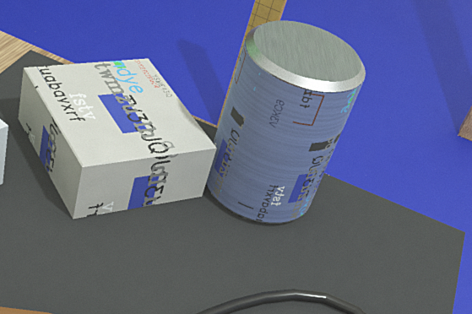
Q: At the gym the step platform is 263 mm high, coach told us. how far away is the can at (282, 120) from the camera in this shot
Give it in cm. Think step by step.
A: True span: about 12.6 cm
Endpoints: (250, 220), (315, 27)
Apparent span = sqrt((315 - 250)^2 + (220 - 27)^2) = 204 px
Focal length: about 800 px
Depth = focal length * true span / apparent span = 800 * 12.6 / 204 = 49.4 cm
